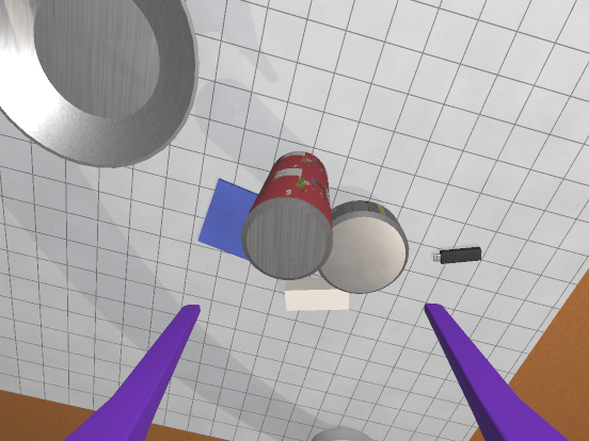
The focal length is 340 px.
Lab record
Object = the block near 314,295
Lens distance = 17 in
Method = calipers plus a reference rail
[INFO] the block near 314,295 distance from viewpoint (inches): 17
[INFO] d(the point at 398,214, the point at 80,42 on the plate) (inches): 16
